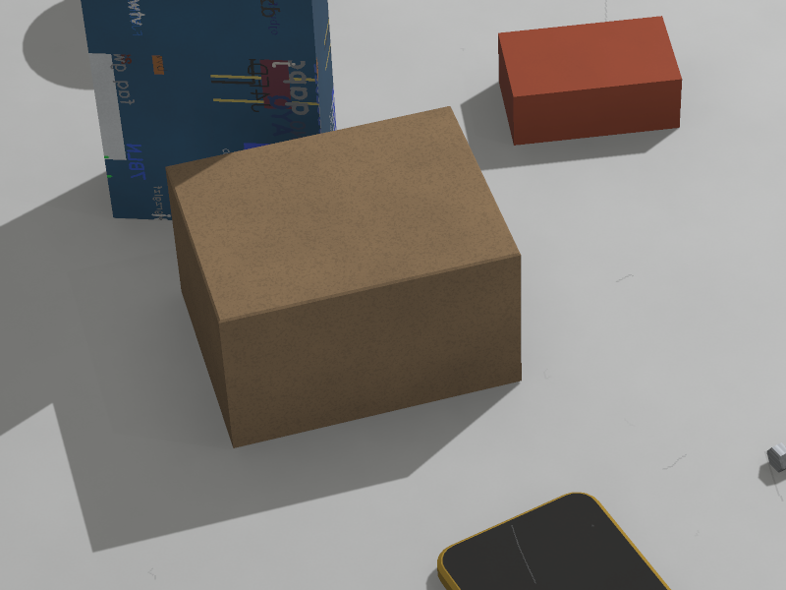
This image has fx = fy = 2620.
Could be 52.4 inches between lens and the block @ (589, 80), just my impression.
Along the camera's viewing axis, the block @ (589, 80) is 44.2 inches out.
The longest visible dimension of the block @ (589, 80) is 3 inches.
